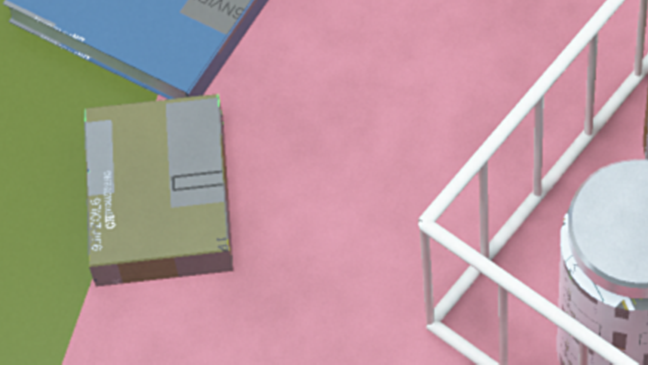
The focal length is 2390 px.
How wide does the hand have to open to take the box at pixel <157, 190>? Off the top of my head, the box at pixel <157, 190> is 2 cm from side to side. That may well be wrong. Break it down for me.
Depth ≈ 127.8 cm
Edges: (87, 194), (228, 185)
Size in the image = √((228 - 87)² + (194 - 185)²) = 141 px
Physical size = depth · size in the image / focal length = 127.8 · 141 / 2390 = 7.5 cm
